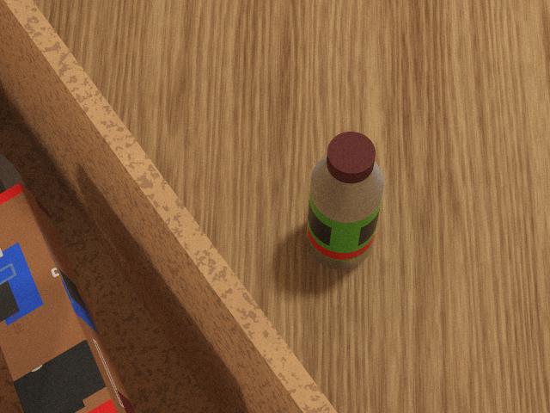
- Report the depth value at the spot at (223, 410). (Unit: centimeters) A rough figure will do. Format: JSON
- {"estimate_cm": 80}
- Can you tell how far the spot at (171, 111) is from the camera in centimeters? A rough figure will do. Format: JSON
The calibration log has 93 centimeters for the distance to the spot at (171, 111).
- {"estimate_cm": 93}
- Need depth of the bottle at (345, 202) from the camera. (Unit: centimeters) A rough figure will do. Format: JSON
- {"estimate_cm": 79}
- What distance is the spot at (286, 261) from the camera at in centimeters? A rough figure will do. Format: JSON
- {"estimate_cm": 88}
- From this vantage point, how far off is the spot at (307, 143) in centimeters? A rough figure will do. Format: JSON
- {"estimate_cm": 92}
